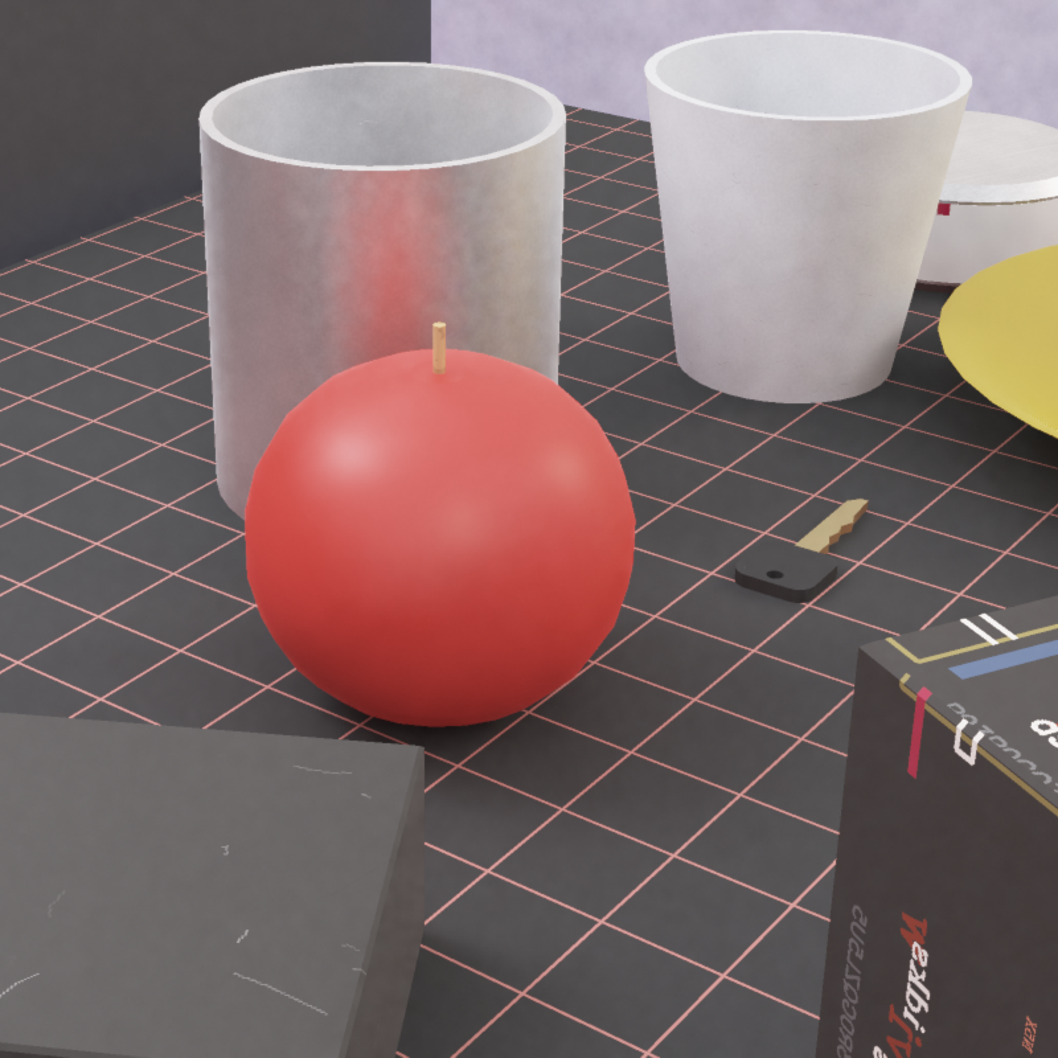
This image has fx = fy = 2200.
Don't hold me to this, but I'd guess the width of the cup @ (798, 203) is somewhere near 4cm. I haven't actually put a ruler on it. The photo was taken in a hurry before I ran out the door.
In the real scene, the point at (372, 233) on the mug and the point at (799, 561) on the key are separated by 13cm, point to point.
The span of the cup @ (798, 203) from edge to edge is 7cm.
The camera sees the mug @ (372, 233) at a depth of 49cm.
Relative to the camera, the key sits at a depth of 52cm.
